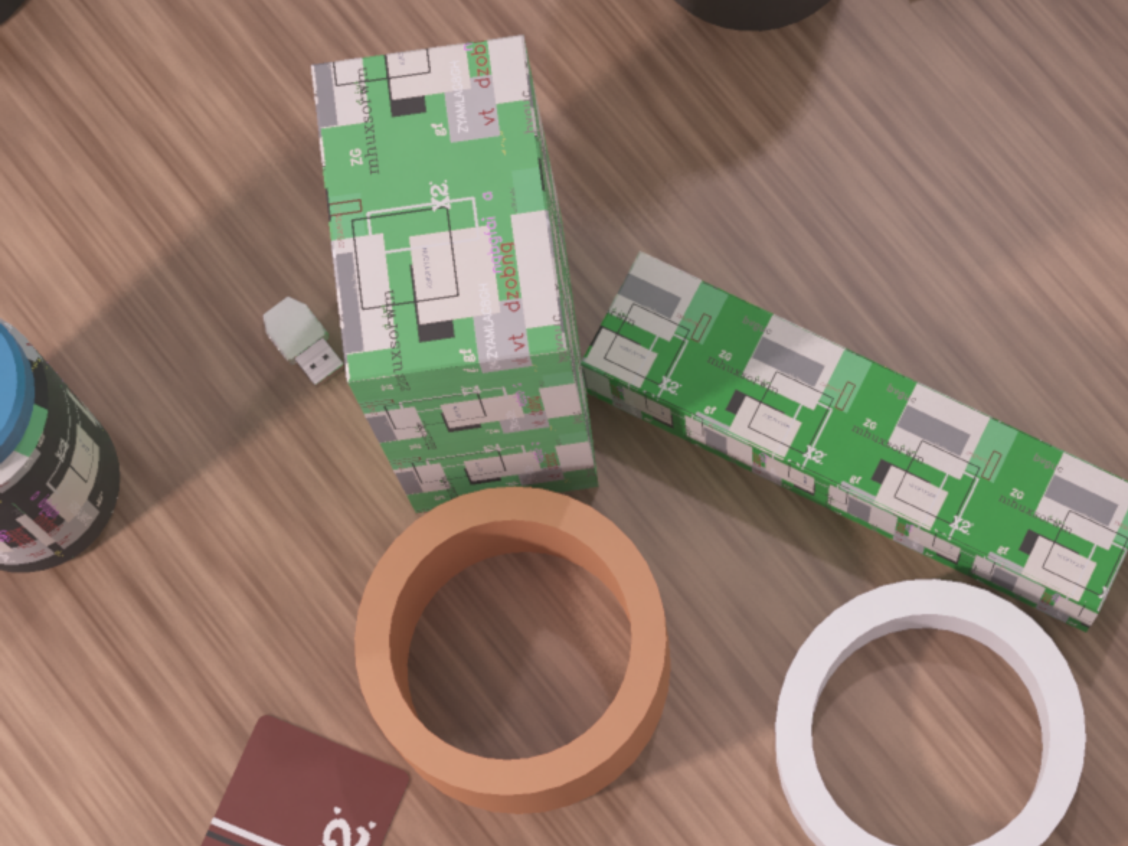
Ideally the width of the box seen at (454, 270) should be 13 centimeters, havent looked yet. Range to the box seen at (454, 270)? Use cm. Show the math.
Real size ≈ 6.8 cm
Edge pixels: (338, 292), (566, 260)
Size in the image = √((566 - 338)² + (292 - 260)²) = 230 px
Focal length ≈ 2840 px
Distance from the camera = focal length × real size / size in the image = 2840 × 6.8 / 230 = 84.0 cm
